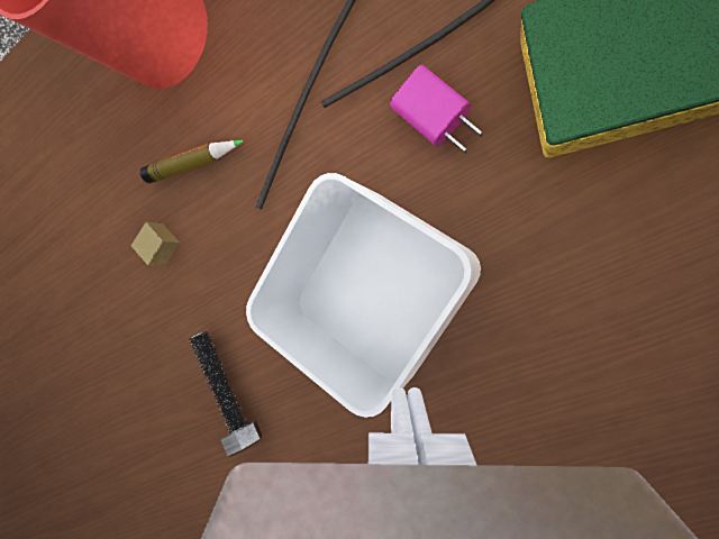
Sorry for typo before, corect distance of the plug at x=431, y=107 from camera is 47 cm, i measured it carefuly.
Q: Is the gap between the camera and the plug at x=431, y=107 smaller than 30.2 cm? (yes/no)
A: No.
